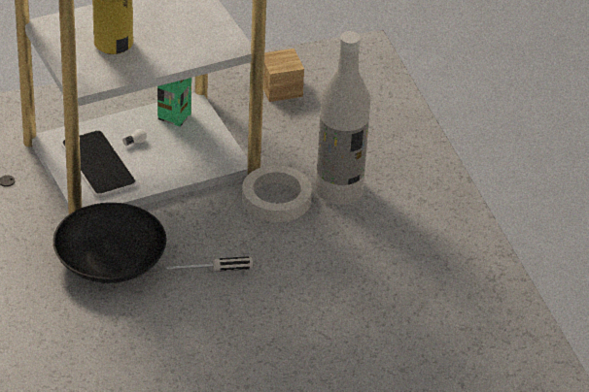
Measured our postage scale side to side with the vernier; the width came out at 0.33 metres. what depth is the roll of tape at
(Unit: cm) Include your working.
Real size: about 10.9 cm
Edges: (242, 193), (311, 193)
Size in pixels = 311 - 242 = 69 px
Focal length: about 1980 px
Depth = focal length * real size / size in pixels = 1980 * 10.9 / 69 = 312.8 cm
